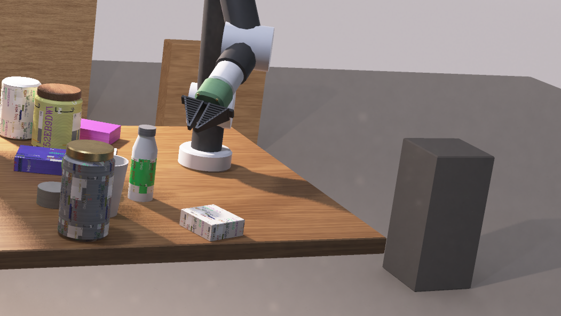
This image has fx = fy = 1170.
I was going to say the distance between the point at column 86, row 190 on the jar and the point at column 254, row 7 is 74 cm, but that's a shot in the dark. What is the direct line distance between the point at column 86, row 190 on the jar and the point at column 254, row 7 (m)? Approx. 0.48 m.
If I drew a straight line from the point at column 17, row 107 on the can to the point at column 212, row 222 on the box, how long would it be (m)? Approx. 0.58 m.
